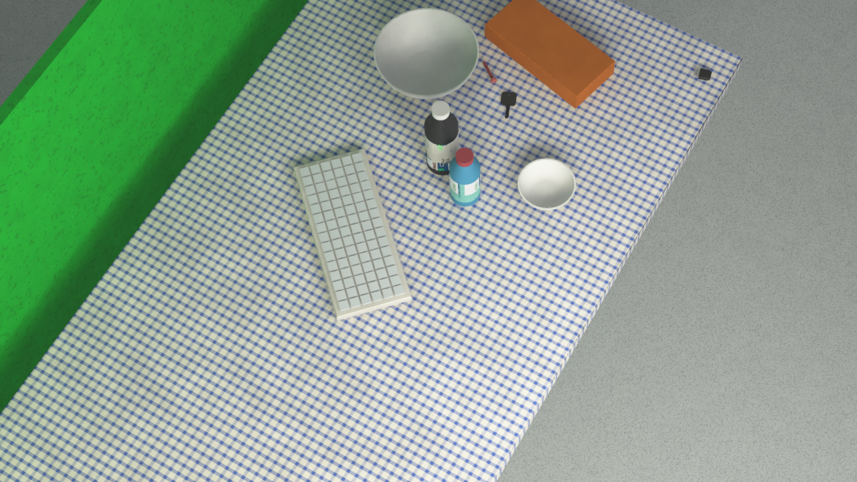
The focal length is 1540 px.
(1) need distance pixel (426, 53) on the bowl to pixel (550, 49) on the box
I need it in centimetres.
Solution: 23 centimetres
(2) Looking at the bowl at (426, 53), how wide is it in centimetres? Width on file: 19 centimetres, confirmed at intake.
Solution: 19 centimetres
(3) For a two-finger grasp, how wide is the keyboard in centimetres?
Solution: 13 centimetres
